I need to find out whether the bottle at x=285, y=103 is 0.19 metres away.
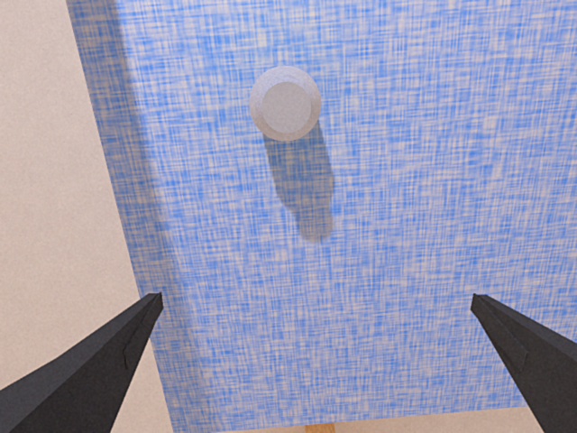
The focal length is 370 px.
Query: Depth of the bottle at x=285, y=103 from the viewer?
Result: 0.221 metres
